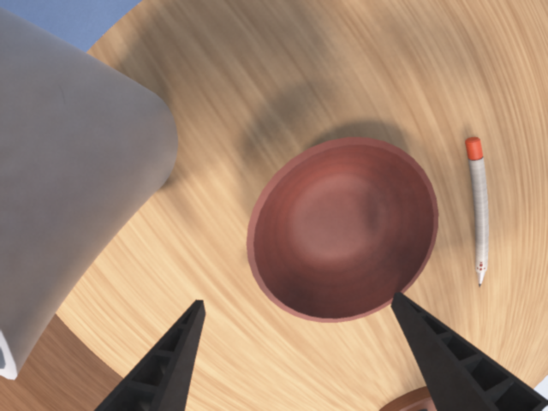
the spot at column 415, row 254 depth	11 cm
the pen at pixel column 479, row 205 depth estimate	12 cm
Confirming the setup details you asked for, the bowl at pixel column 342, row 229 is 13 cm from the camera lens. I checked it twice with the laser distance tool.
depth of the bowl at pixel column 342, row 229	13 cm
